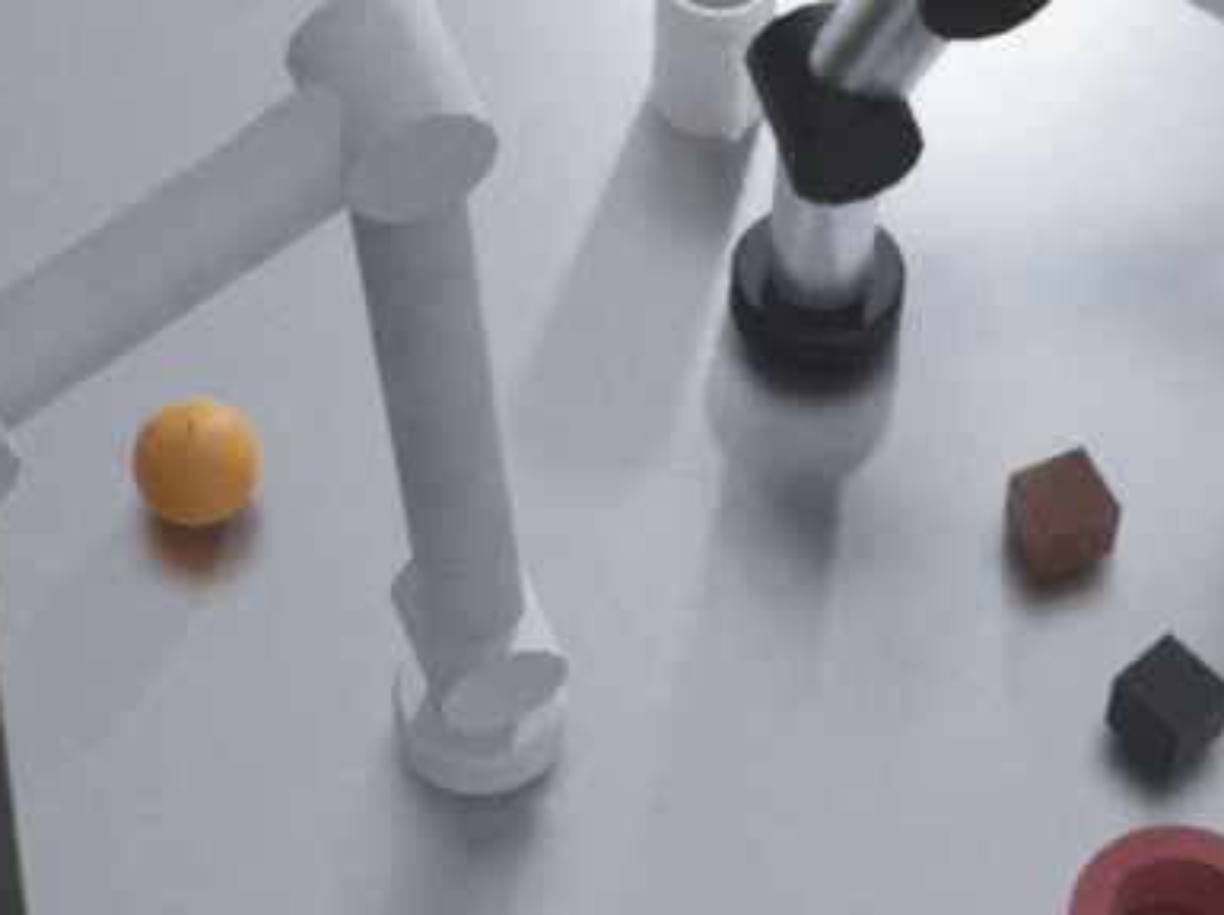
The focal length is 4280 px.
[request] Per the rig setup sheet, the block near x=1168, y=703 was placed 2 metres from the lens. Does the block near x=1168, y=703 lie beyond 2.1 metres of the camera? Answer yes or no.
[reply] no
